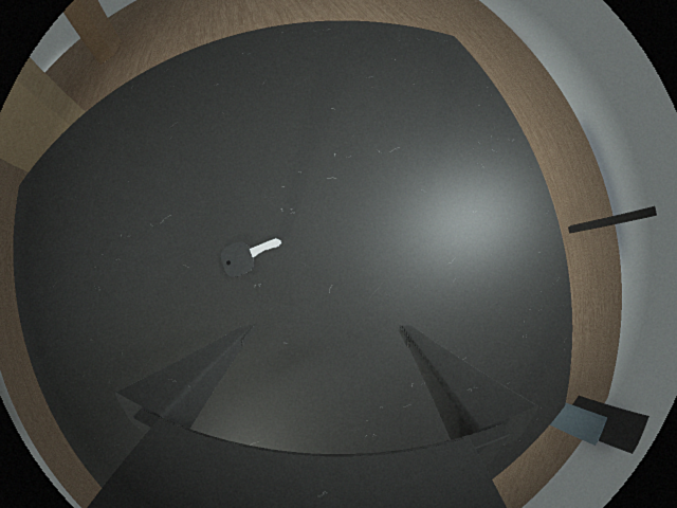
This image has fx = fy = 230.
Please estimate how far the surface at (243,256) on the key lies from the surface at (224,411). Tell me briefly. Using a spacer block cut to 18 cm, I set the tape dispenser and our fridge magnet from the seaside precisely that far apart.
~14.8 cm
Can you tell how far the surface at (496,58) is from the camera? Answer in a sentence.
The depth is 130 cm.
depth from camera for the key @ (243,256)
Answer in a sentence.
The key @ (243,256) sits about 17.3 cm away.
